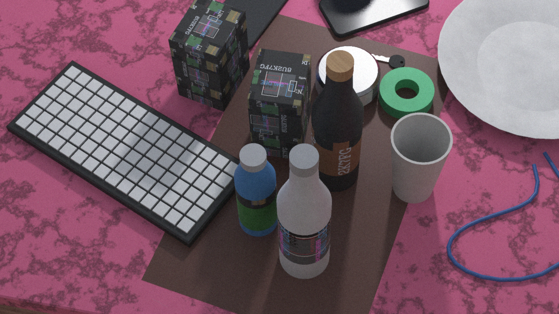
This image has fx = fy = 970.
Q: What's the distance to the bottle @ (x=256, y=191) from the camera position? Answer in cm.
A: 109 cm.
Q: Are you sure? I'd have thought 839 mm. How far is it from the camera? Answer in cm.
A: 109 cm.
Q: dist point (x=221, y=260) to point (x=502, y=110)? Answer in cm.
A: 41.3 cm.
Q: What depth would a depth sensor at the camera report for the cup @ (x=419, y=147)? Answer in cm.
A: 118.5 cm.
